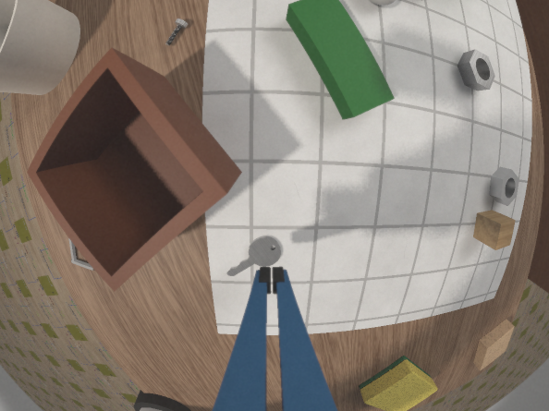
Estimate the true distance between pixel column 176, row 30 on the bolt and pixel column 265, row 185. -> About 13.2 cm, straight-line.
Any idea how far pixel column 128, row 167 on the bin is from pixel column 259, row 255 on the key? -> Straight line: 12.1 cm.
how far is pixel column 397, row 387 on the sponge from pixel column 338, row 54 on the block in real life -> Roughly 33.5 cm in a straight line.
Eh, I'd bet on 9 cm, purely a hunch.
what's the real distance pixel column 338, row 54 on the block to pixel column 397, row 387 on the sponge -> It's about 33.5 cm.
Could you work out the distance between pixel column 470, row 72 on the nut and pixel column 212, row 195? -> roughly 22.1 cm
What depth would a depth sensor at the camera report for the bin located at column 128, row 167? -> Looks like 16.2 cm.
